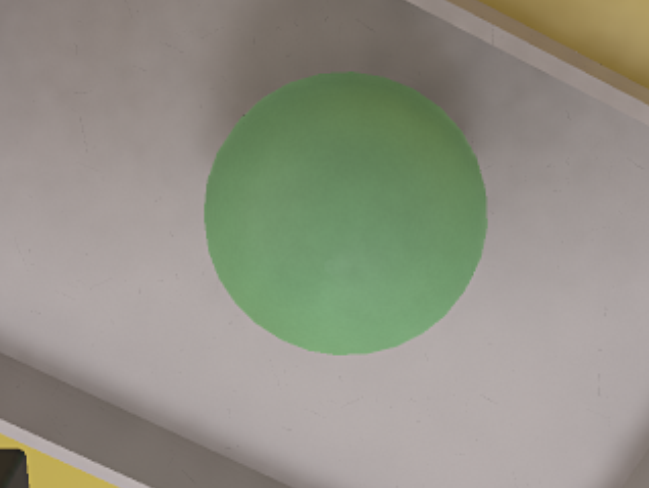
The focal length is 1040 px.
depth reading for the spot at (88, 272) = 22.2 cm
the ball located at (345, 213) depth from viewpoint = 16 cm
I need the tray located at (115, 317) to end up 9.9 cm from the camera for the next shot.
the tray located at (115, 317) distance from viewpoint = 22.5 cm
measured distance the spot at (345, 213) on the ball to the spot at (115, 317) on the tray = 8.4 cm
